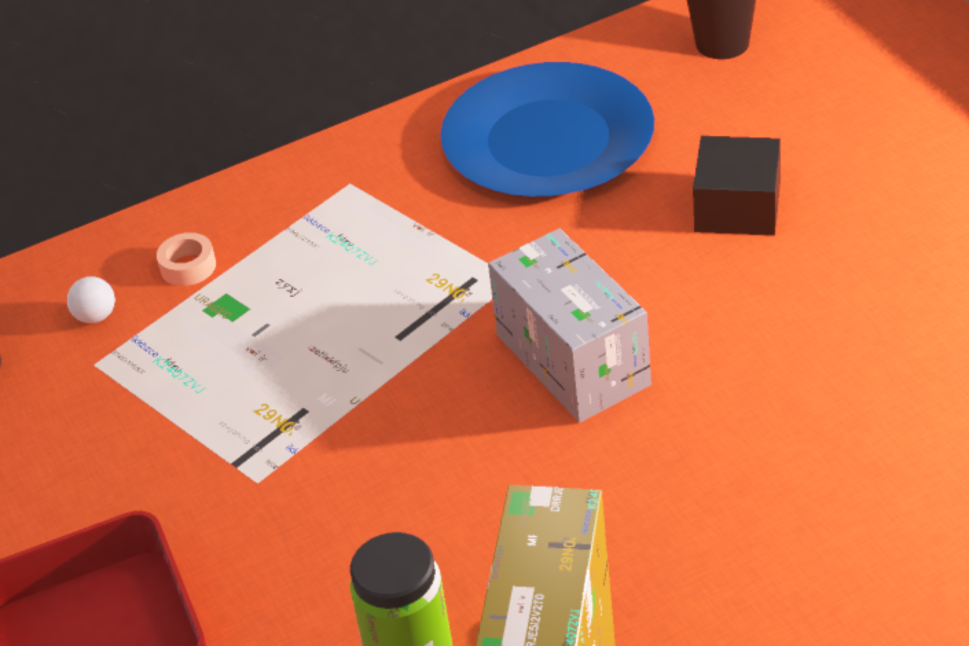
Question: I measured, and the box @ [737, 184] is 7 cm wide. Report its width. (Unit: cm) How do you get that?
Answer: Real size: about 7.0 cm, as given
There's nothing to calculate: the width is 7.0 cm.
